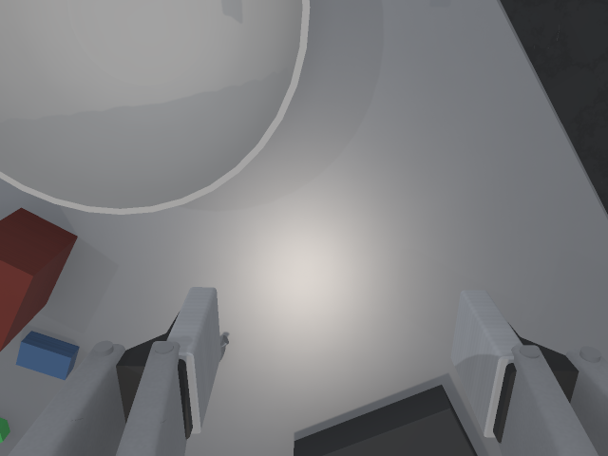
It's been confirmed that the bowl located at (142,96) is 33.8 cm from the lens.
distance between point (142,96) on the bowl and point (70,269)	15.9 cm.
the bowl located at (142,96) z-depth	33.8 cm.
